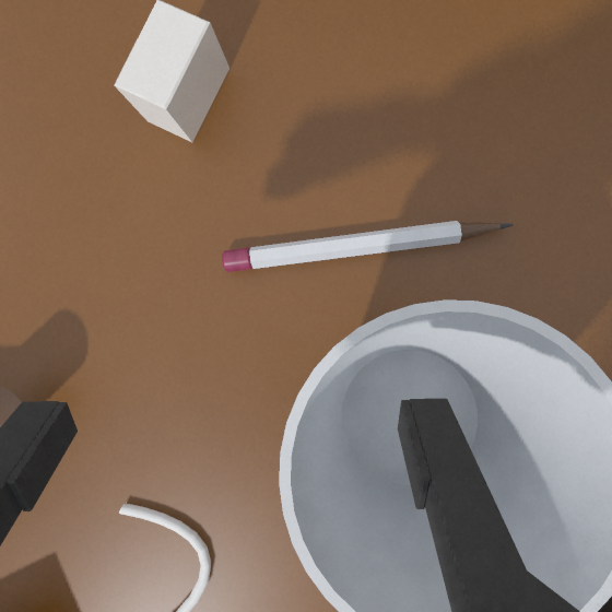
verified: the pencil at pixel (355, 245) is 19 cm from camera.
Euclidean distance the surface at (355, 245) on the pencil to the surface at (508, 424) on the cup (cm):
9
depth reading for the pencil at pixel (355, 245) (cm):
19
